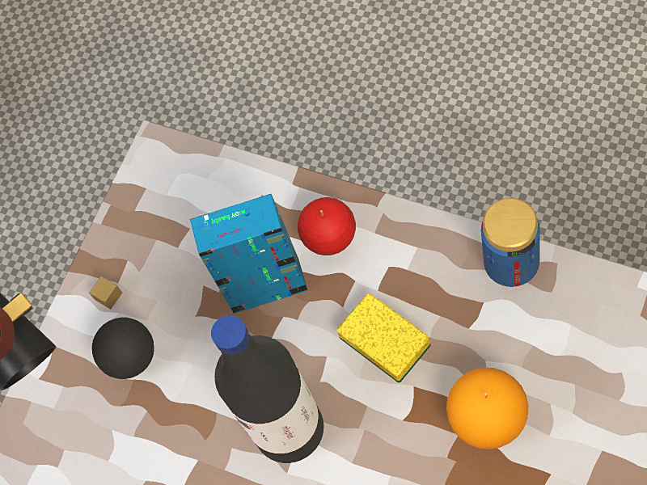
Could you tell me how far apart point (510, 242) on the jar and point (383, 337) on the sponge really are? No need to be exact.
around 17 cm
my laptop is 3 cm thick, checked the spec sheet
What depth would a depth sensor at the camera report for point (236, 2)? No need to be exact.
around 249 cm
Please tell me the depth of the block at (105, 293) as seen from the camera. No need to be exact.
around 145 cm
